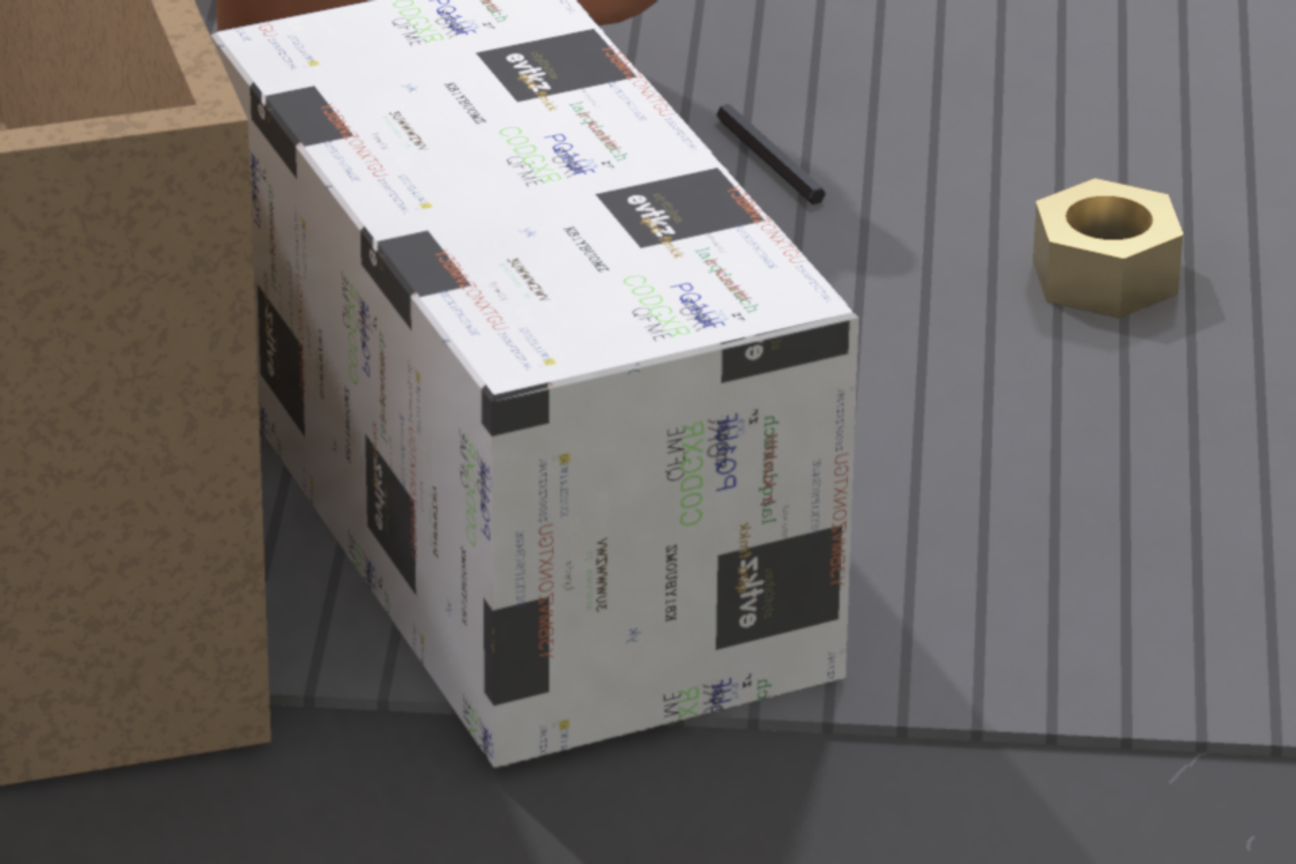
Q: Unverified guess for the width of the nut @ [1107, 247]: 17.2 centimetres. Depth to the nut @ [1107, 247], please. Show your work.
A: Actual size ≈ 2.8 cm
Edges: (1035, 244), (1180, 252)
Size in the image = √((1180 − 1035)² + (252 − 244)²) = 145 px
Focal length ≈ 5250 px
Depth = focal length × actual size ÷ size in the image = 5250 × 2.8 ÷ 145 = 101.4 cm
